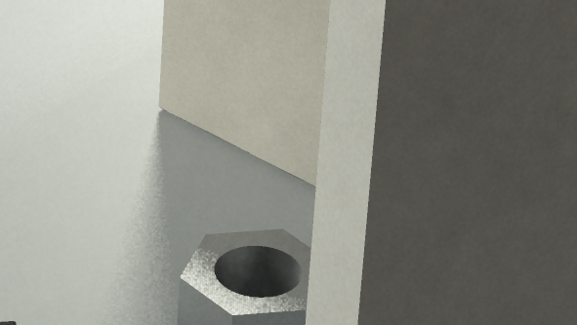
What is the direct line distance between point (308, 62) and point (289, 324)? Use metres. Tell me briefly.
It comes to 0.08 m.
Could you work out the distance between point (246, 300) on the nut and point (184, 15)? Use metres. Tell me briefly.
About 0.101 m, straight-line.
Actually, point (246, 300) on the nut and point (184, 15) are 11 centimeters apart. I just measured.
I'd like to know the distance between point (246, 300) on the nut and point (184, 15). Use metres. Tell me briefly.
The stated value is 0.11 m.
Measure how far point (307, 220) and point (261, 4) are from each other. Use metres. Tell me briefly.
0.058 m
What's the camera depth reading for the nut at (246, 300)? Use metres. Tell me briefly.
1.08 m.
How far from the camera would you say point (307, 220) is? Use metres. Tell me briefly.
1.143 m from the camera.
